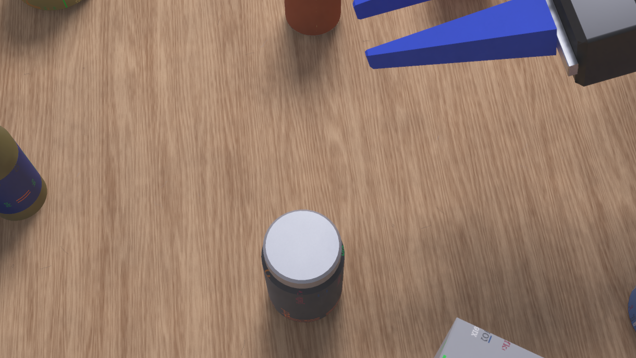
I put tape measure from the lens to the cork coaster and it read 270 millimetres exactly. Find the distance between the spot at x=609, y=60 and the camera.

456 millimetres

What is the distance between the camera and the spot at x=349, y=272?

654 millimetres

